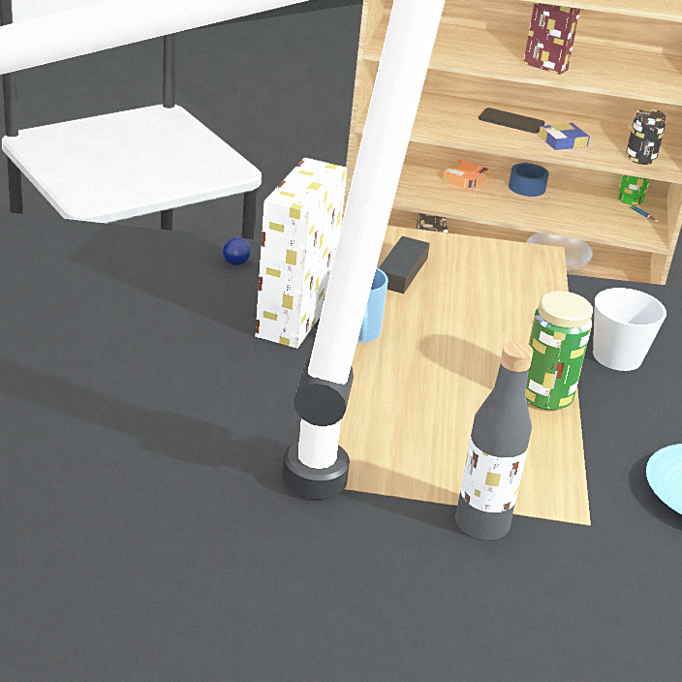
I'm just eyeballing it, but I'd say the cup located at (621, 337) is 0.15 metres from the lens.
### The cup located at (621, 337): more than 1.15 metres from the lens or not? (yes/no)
Yes

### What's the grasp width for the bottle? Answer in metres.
It measures about 0.06 metres.

